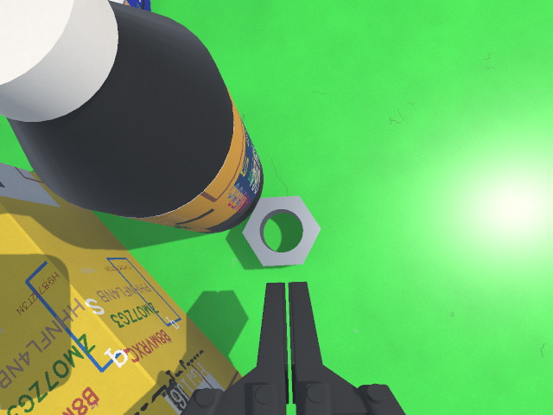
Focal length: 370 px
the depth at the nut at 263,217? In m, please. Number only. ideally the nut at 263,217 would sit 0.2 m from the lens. 0.174
